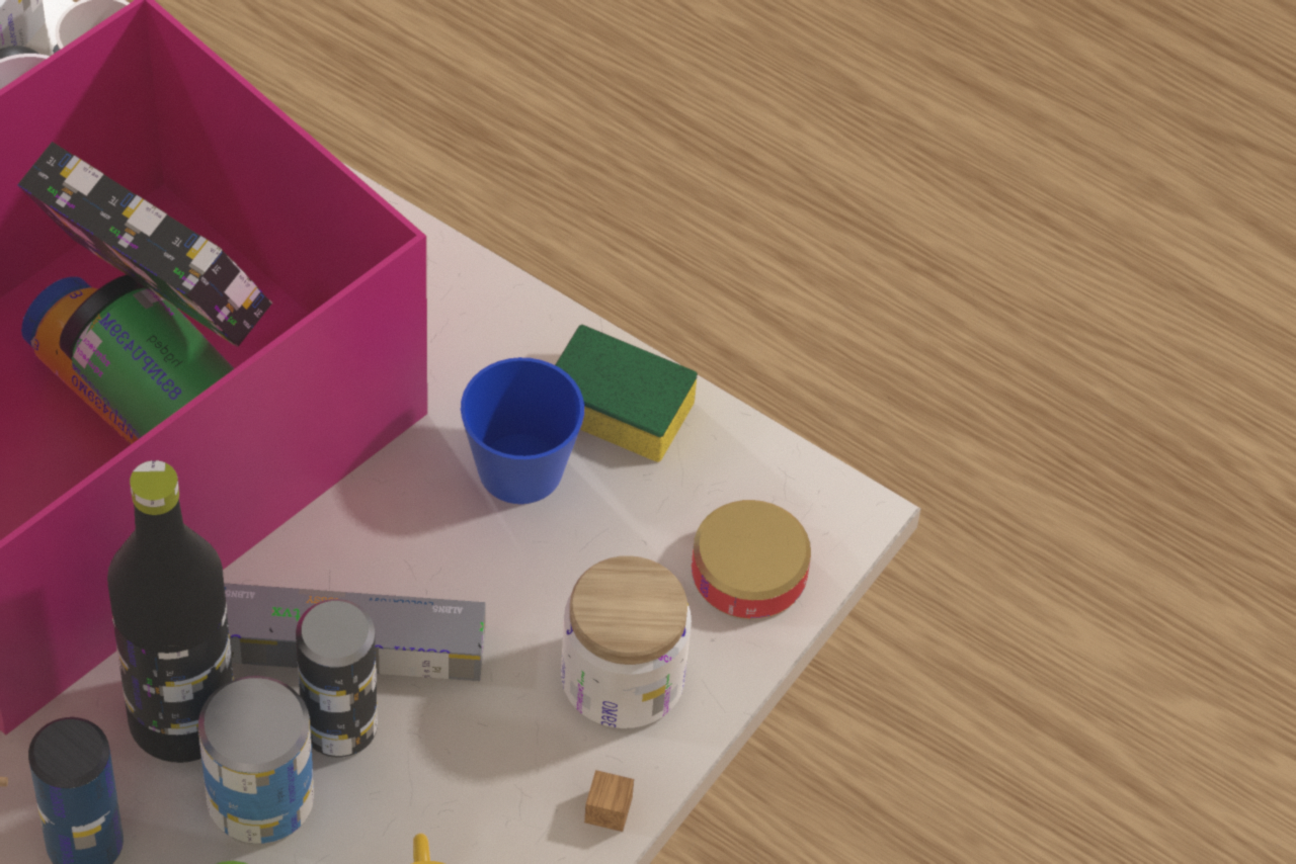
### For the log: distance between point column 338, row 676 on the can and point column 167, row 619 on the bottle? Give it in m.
I get 0.13 meters.

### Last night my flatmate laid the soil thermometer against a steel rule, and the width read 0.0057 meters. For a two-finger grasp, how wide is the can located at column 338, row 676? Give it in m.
0.05 meters or so.

